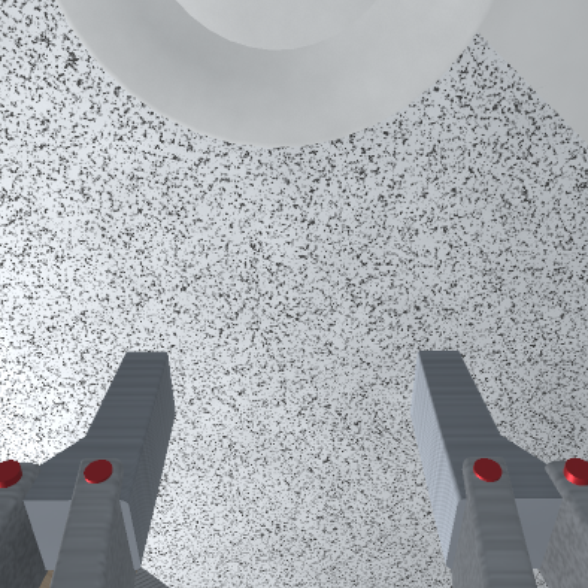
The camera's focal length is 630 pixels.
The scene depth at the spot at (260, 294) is 0.49 metres.
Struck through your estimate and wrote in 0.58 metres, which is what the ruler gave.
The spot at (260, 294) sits 0.58 metres from the camera.
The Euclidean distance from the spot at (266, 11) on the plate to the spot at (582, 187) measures 0.299 metres.
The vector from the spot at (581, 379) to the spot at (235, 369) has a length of 0.351 metres.
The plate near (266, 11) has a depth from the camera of 0.44 metres.
